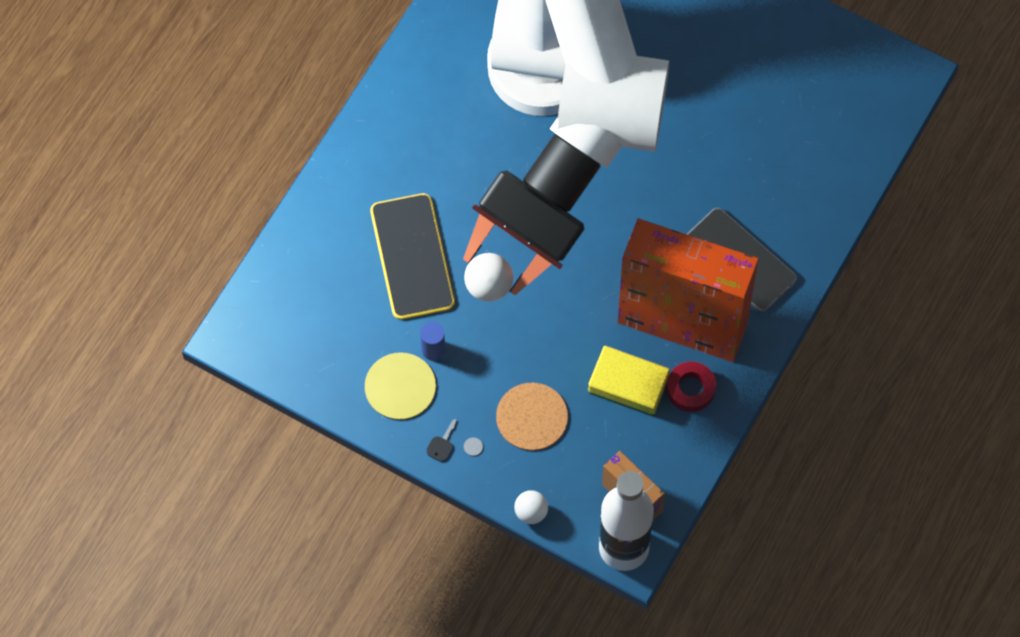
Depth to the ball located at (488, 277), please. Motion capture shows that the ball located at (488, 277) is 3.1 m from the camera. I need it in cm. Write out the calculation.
Distance ≈ 310.0 cm, as given
No estimate is needed, so the answer is 310.0 cm.
